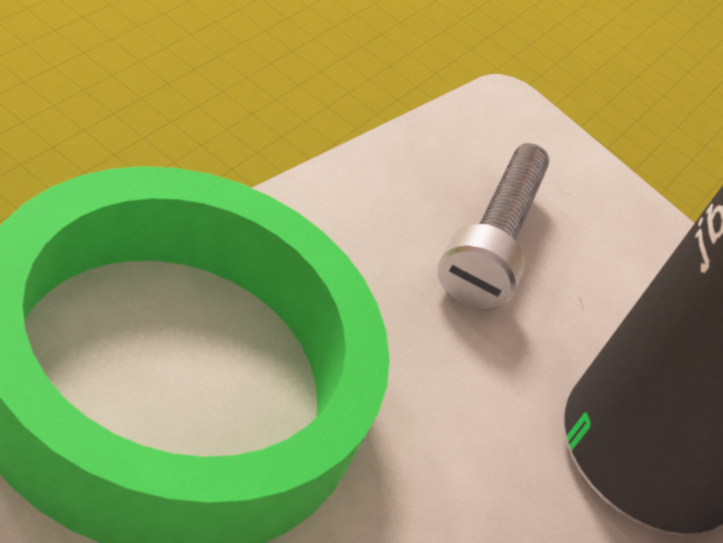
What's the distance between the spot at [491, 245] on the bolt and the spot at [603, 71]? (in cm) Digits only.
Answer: 14.7
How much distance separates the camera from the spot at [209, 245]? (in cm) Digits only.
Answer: 32.7
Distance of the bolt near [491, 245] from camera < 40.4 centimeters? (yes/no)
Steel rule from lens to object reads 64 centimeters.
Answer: No.
